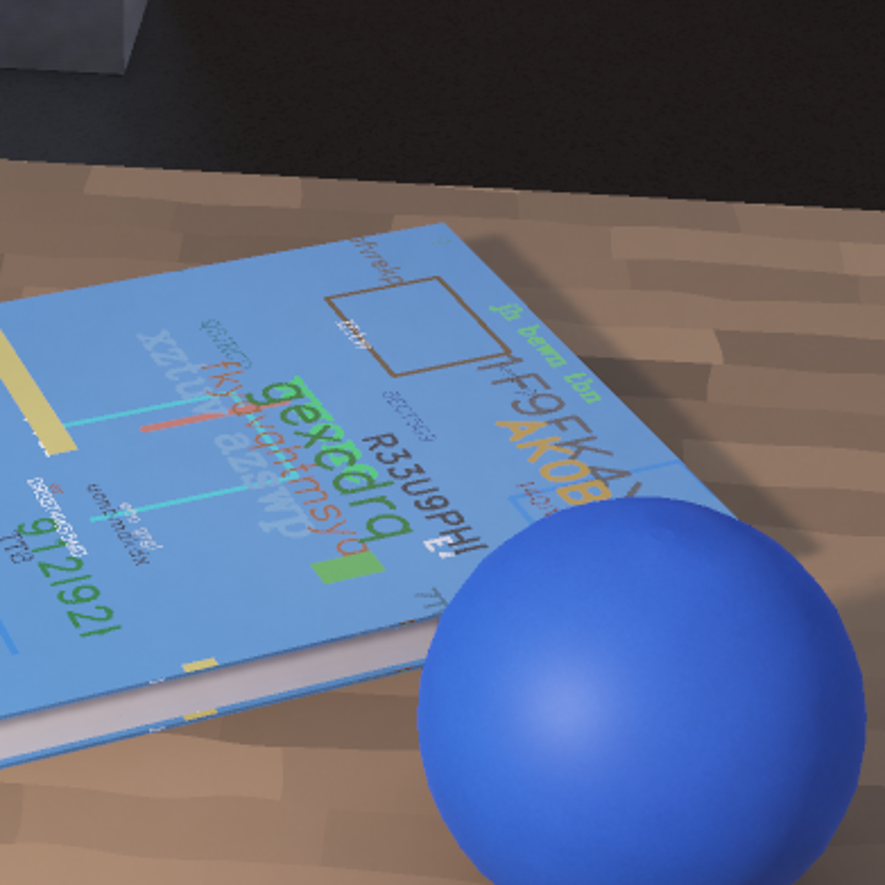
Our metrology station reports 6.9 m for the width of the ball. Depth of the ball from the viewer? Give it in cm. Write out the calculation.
6.9 m can't be right, so I'll go by the picture.
True size: about 6.9 cm
Edge pixels: (482, 560), (799, 877)
Apparent size = sqrt((799 - 482)^2 + (877 - 560)^2) = 448 px
Focal length: about 2580 px
Depth = focal length * true size / apparent size = 2580 * 6.9 / 448 = 39.7 cm
